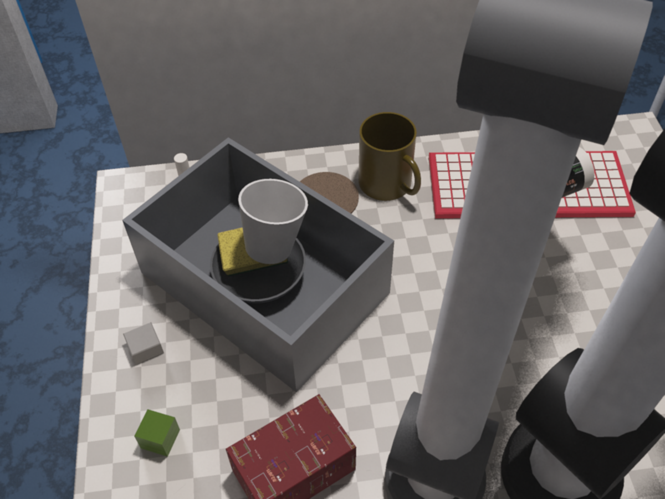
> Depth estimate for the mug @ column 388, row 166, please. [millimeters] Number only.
1113
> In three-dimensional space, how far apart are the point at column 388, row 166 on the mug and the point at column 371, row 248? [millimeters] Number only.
163
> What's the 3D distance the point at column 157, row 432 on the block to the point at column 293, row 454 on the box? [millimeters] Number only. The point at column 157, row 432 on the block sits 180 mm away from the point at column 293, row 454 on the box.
180
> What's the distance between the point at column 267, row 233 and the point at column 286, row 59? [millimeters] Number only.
585
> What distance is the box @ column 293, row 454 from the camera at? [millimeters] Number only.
883
